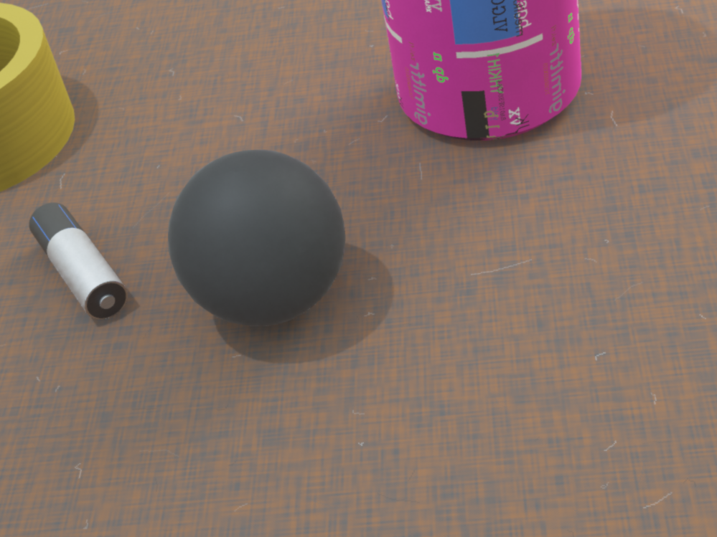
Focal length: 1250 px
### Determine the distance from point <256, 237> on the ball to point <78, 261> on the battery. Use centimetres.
10 centimeters

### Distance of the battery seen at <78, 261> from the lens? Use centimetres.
50.2 centimeters

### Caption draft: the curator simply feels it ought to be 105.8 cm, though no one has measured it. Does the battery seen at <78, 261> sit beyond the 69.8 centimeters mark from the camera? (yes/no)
no

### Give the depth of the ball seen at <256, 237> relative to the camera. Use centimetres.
43.8 centimeters

